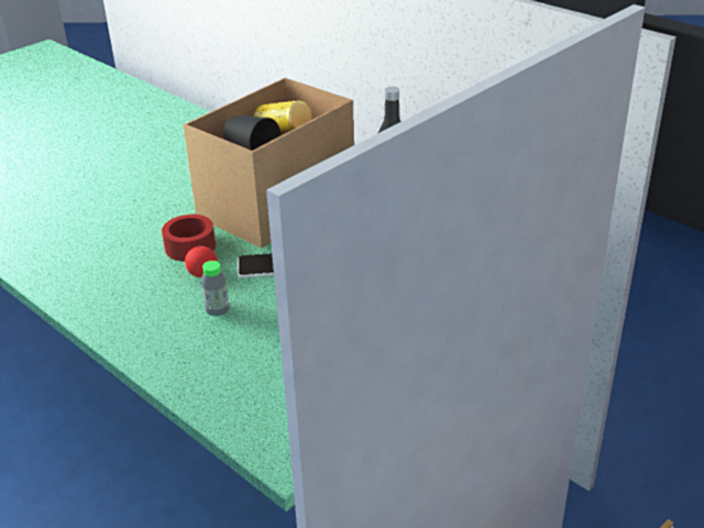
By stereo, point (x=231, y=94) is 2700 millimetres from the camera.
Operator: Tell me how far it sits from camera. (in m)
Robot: 2.7 meters
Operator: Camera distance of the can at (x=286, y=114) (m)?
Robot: 1.88 meters
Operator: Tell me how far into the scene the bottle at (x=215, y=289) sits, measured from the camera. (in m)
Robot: 1.65 meters
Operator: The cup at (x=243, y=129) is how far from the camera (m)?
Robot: 1.84 meters
